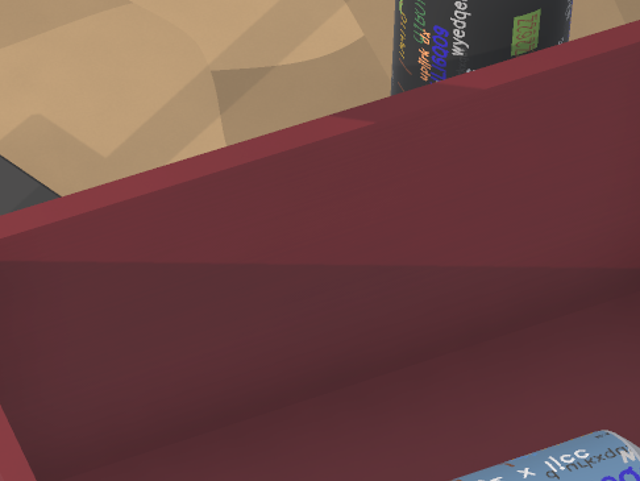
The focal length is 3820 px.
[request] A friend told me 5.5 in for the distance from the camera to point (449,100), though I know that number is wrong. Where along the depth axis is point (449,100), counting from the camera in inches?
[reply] 42.6
